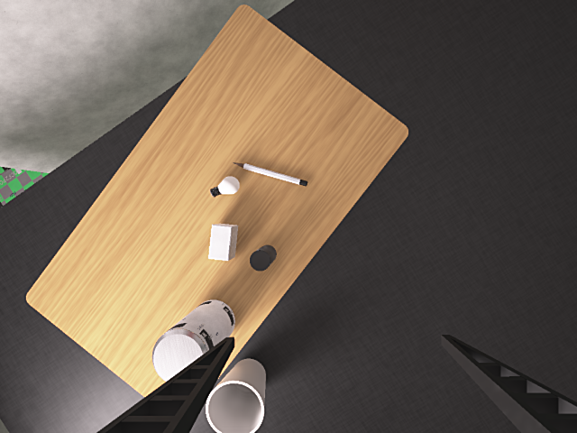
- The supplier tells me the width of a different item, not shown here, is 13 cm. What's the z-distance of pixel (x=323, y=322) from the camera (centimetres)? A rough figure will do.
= 46
